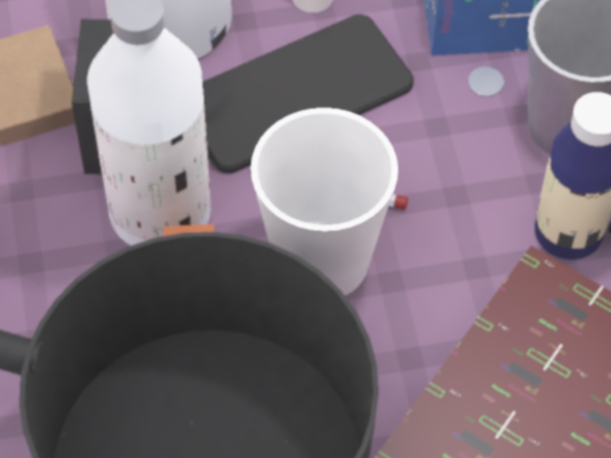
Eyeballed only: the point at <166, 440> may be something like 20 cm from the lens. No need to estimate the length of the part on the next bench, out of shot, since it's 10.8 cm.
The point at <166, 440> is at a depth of 108.2 cm.
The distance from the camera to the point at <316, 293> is 103.5 cm.
